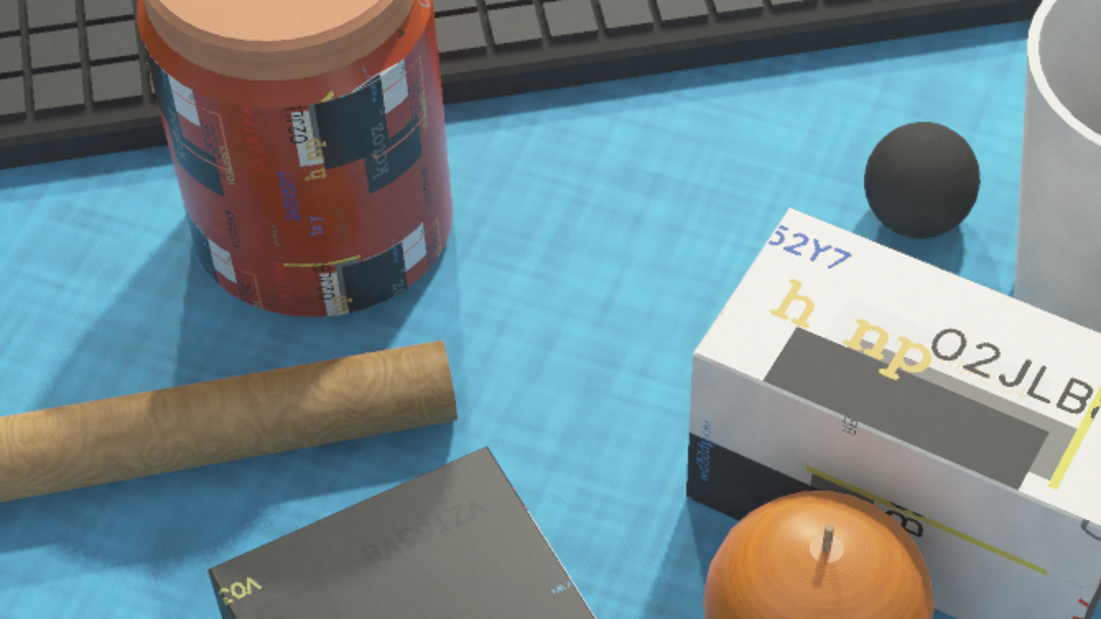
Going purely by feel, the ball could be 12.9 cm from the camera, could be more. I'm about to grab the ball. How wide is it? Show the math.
Distance ≈ 68.2 cm
Edge pixels: (864, 180), (980, 180)
Span in pixels = 980 − 864 = 116 px
Focal length ≈ 2170 px
True span = distance × span in pixels ÷ focal length = 68.2 × 116 ÷ 2170 = 3.6 cm
